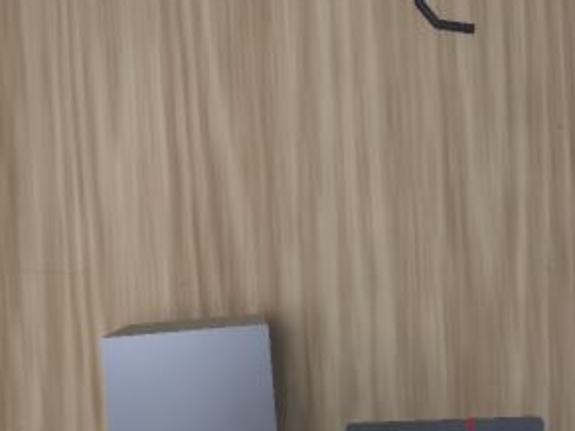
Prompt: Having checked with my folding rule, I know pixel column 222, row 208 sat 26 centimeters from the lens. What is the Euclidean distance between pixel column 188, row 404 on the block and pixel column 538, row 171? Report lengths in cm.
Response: 16 centimeters

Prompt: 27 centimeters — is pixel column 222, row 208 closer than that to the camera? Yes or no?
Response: yes

